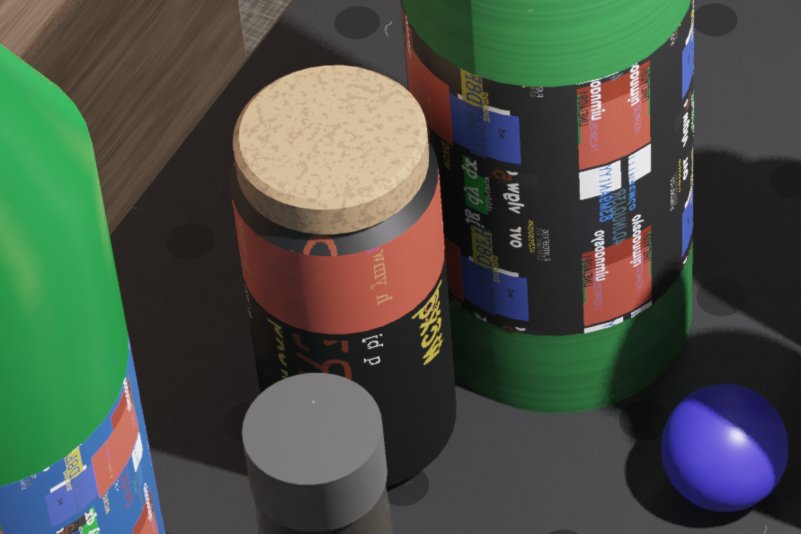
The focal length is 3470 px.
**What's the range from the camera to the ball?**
The ball sits 1065 millimeters from the camera.

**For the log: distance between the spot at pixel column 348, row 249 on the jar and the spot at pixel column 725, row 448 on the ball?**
The spot at pixel column 348, row 249 on the jar and the spot at pixel column 725, row 448 on the ball are 140 millimeters apart.

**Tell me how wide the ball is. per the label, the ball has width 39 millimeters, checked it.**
The physical width of the ball comes out to 39 millimeters.

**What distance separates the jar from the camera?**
The z-distance from the camera to the jar is 1011 millimeters.

